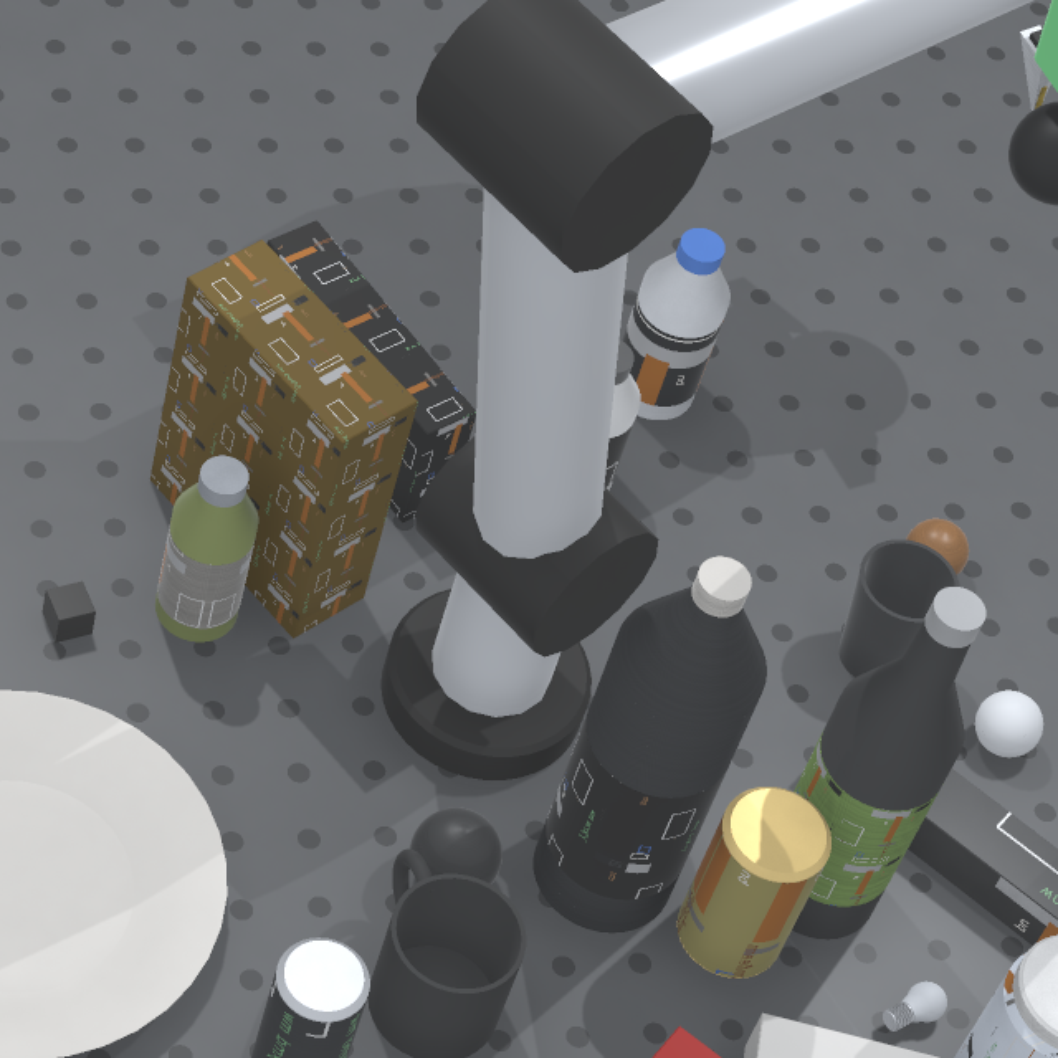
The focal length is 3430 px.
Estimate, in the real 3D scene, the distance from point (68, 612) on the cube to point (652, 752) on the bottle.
Approximately 41 centimetres.
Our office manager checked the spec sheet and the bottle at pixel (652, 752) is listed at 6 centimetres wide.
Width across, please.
6 centimetres.
